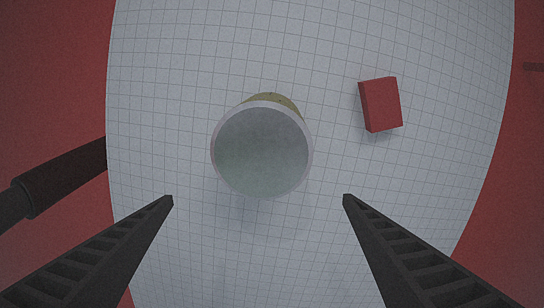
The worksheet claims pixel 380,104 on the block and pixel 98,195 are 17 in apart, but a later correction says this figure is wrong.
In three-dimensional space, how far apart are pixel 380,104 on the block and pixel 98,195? 63.6 in.
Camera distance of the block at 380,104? 9.7 in.
